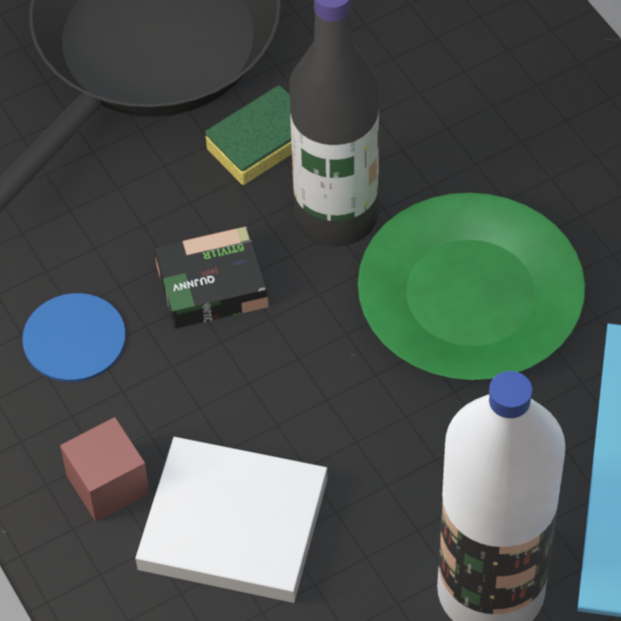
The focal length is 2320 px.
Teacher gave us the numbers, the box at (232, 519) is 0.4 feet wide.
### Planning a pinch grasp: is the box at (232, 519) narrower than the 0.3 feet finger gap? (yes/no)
no

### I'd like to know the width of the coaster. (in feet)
0.3 feet

